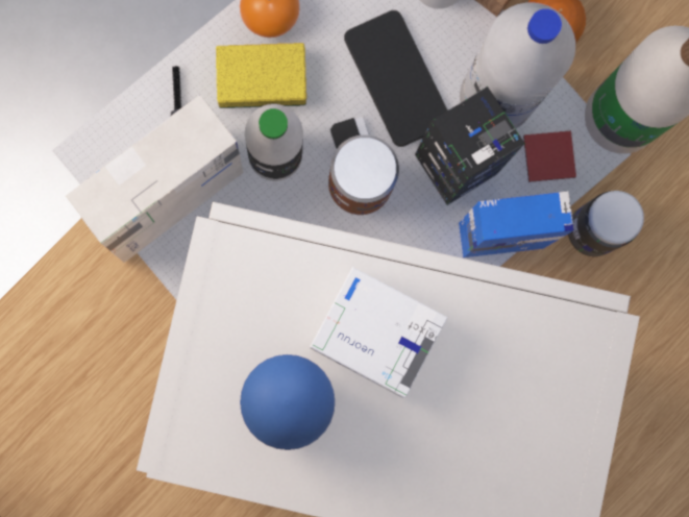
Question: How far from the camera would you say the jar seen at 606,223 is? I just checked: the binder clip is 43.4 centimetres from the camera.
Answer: 148.6 centimetres

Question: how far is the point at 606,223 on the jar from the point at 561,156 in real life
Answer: 14.9 centimetres

